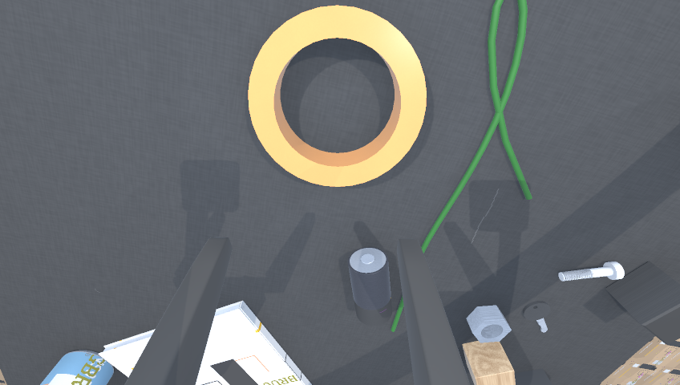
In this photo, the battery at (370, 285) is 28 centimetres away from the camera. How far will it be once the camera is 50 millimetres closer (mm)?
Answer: 230
